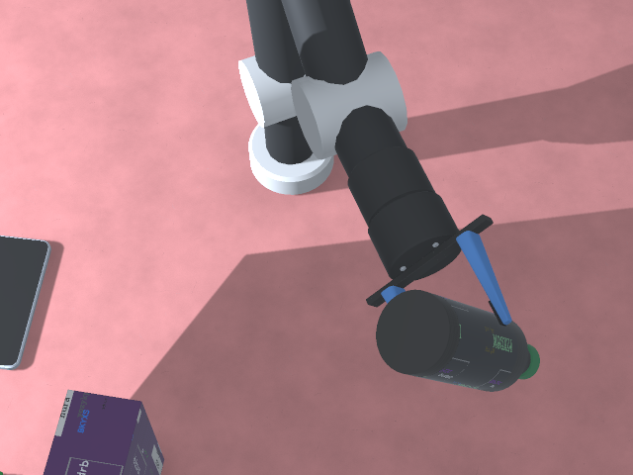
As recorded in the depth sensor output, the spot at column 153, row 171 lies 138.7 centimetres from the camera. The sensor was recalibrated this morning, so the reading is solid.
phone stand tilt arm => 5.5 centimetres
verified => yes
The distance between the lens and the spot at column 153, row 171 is 138.7 centimetres.
